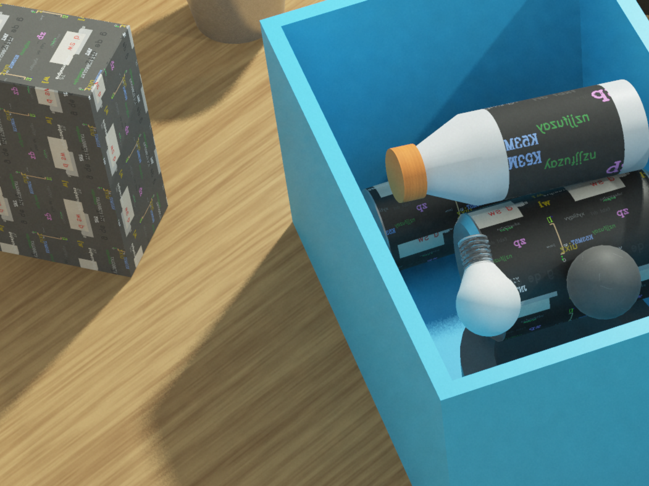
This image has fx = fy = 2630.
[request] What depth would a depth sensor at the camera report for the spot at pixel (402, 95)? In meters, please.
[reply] 1.56
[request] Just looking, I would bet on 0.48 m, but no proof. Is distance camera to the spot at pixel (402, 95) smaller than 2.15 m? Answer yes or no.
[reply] Yes
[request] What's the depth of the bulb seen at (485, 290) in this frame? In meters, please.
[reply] 1.39
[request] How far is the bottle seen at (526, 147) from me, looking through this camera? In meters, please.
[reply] 1.41
